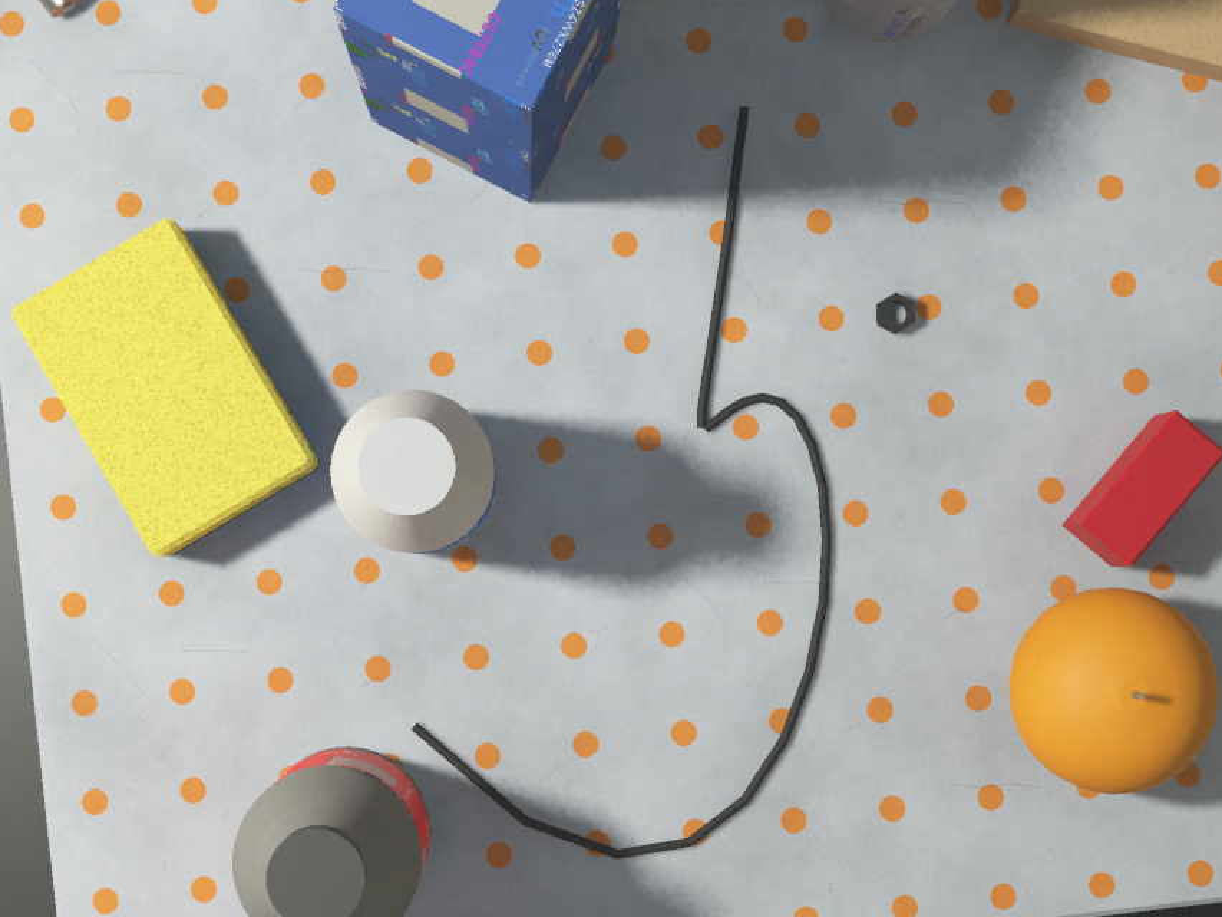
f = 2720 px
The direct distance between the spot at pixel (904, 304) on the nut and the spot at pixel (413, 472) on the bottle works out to 228 mm.
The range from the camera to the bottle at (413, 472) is 832 mm.
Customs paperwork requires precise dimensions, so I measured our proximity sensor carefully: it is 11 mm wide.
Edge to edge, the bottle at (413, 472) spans 51 mm.
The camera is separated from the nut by 972 mm.
